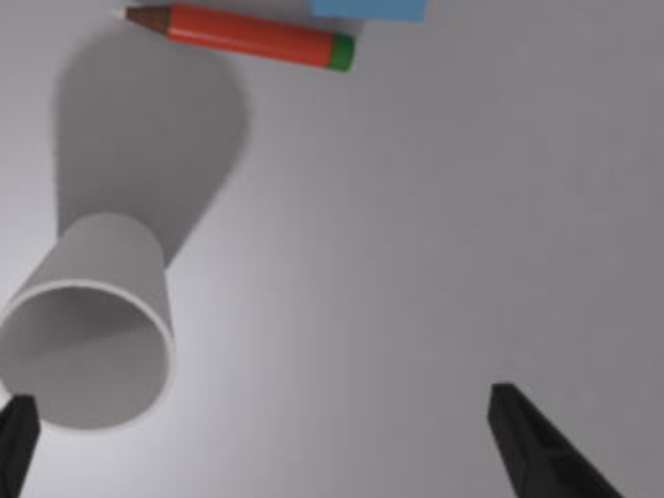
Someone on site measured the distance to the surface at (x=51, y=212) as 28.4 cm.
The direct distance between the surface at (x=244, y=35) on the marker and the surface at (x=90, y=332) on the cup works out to 12.1 cm.
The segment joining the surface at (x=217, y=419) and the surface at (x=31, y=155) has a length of 13.5 cm.
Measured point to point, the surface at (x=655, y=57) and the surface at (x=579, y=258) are 8 cm apart.
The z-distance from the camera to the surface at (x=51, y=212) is 28.4 cm.
